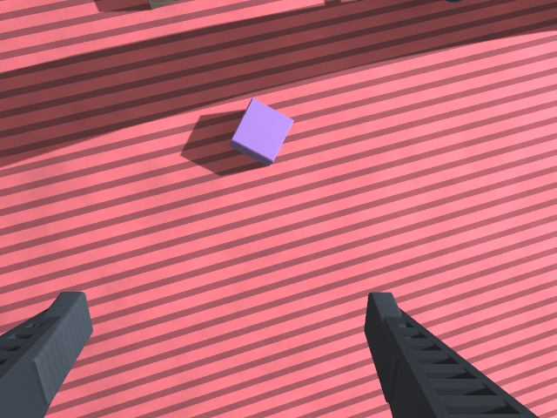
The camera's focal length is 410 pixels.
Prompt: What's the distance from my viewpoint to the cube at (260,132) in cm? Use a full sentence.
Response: The range from the camera to the cube at (260,132) is 32.8 cm.

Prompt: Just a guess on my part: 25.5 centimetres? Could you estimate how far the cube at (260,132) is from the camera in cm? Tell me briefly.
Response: The camera depth at the cube at (260,132) is 32.8 cm.

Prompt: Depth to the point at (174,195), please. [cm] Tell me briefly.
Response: The camera depth at the point at (174,195) is 35.7 cm.

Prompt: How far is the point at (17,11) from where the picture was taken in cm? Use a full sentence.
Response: In camera coordinates, the point at (17,11) has a depth of 33.9 cm.

